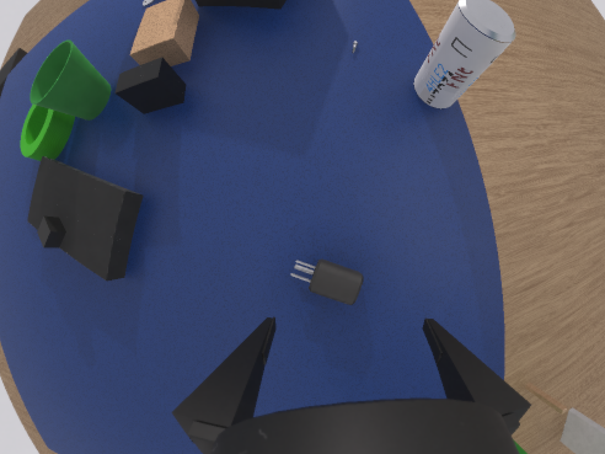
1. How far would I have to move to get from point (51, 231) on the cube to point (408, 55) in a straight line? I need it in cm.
approximately 47.8 centimeters
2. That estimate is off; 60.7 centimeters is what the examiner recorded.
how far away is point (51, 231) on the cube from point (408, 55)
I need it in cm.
60.7 centimeters
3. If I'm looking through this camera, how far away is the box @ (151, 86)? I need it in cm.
approximately 28.7 centimeters
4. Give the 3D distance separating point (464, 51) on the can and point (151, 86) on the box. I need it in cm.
approximately 37.8 centimeters
